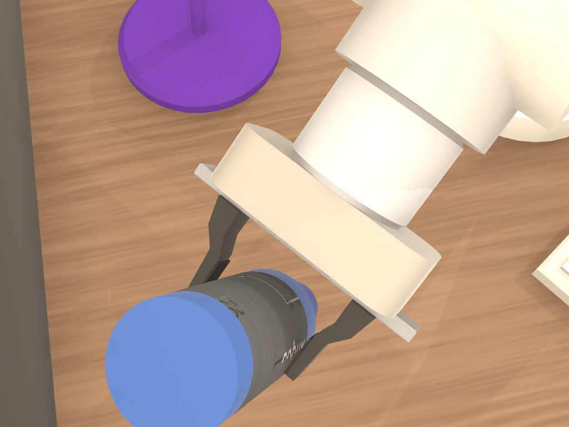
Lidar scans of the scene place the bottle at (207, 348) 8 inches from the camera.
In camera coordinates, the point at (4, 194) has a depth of 13 inches.
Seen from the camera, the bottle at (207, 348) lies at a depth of 8 inches.
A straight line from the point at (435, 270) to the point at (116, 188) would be 7 inches long.
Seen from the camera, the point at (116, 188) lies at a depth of 16 inches.
